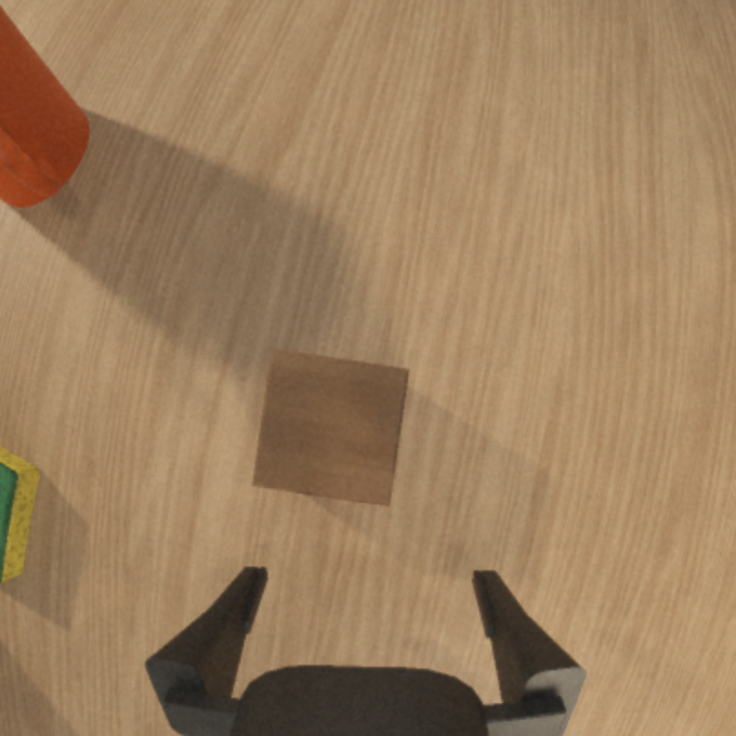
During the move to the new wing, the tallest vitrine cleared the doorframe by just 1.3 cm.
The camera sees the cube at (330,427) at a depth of 16.3 cm.
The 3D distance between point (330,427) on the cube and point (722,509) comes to 22.4 cm.
